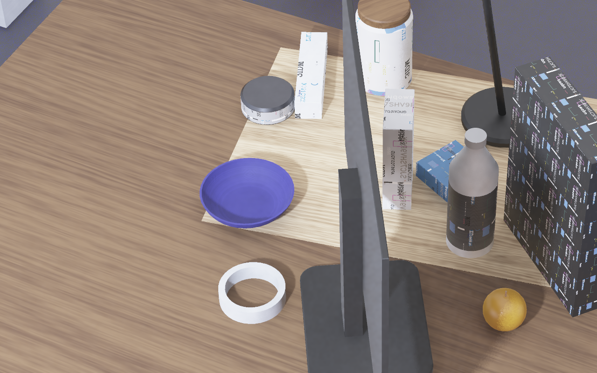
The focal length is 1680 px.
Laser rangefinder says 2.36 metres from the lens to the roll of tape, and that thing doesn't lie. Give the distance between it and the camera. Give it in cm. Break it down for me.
Distance from the camera ~ 236.0 cm (given)
So the depth is 236.0 cm.
